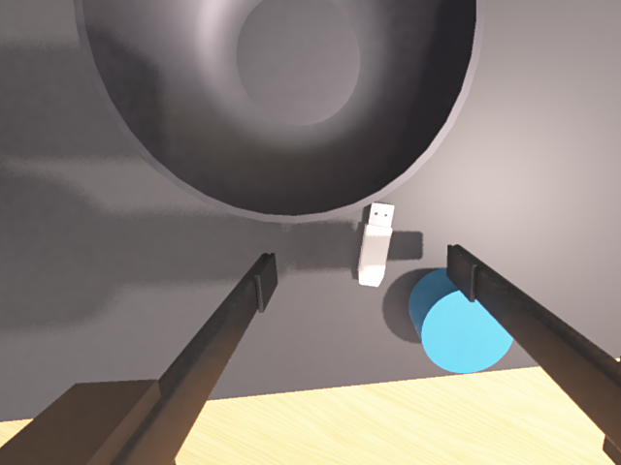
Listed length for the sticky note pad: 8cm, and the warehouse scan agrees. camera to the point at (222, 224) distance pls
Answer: approx. 18cm
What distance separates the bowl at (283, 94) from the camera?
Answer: approx. 15cm
